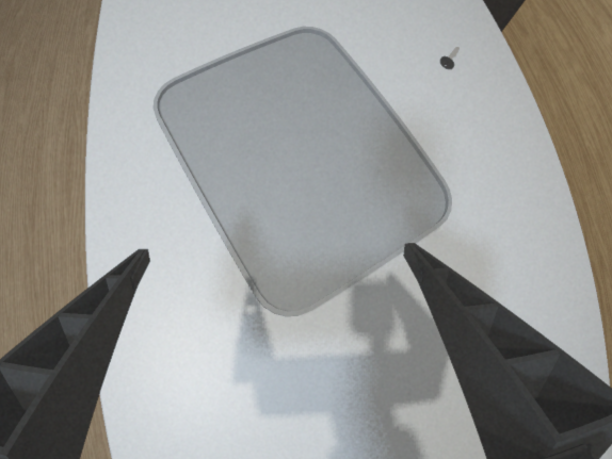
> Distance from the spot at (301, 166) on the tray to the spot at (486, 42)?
Looks like 35.1 centimeters.
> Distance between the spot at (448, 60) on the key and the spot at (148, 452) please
approx 55.5 centimeters
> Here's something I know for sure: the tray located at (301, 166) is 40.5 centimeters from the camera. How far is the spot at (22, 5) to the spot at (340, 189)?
I get 220.2 centimeters.
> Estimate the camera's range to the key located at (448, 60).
47.7 centimeters from the camera.
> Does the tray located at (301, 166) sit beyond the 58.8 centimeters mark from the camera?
No.
